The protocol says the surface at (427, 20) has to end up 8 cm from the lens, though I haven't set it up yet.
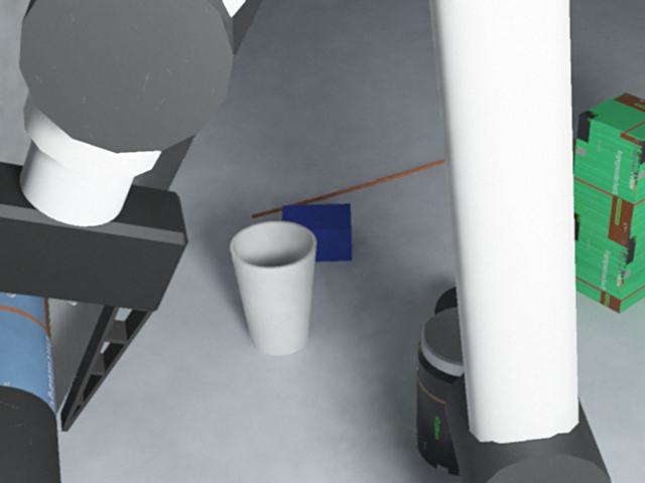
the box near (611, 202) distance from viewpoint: 113 cm
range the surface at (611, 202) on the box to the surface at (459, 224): 53 cm
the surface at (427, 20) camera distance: 184 cm
